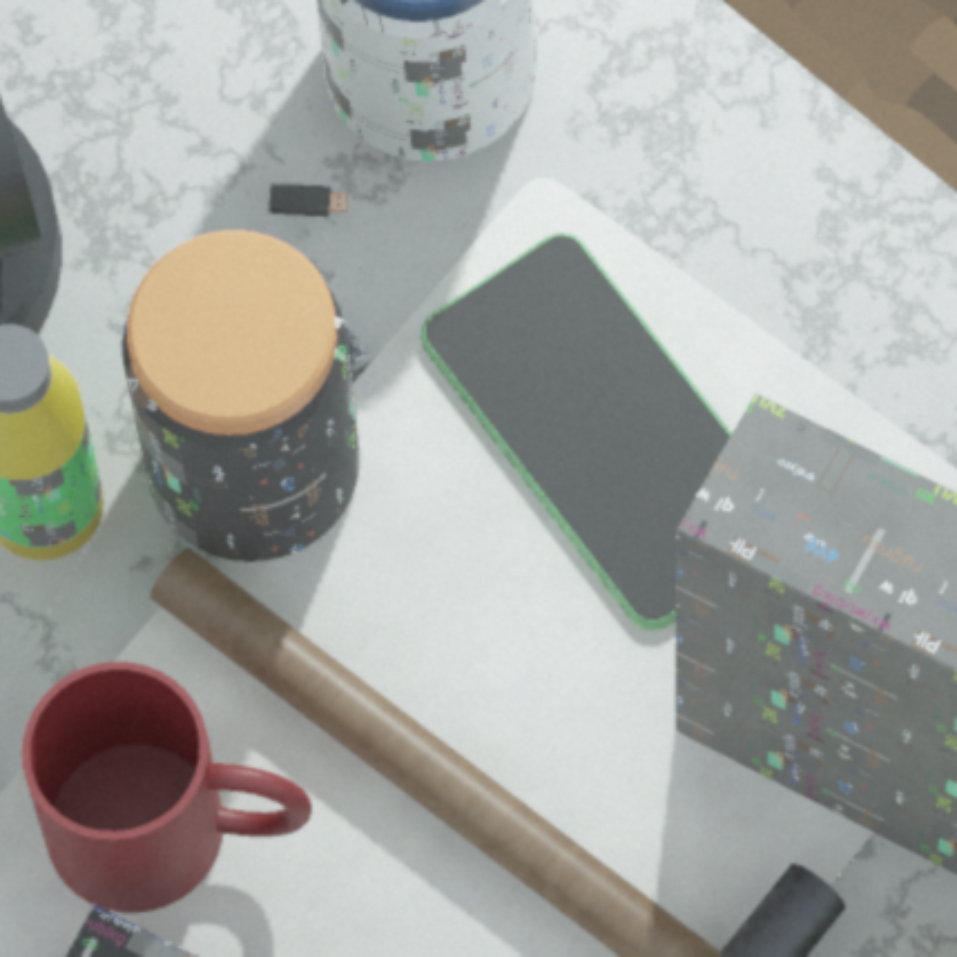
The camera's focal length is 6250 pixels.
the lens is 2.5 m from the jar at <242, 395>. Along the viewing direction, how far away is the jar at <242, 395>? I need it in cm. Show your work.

Depth = 250.0 cm, as given
Answer: 250.0 cm
